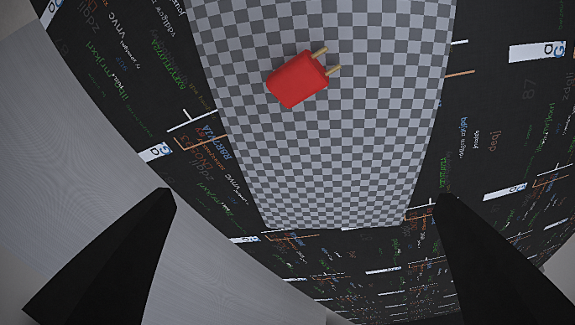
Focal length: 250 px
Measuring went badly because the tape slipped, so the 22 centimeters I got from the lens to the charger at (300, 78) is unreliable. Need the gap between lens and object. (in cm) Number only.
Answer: 19.3
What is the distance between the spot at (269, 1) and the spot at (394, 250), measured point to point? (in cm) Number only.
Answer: 47.4
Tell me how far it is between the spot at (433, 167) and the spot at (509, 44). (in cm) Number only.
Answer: 17.6
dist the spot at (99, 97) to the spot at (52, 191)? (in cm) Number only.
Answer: 27.3
